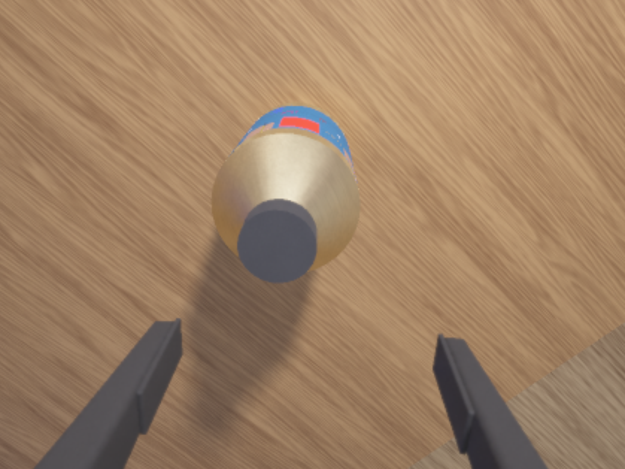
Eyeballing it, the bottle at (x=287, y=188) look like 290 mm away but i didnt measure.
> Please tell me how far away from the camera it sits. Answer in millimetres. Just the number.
193
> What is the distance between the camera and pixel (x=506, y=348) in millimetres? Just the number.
369
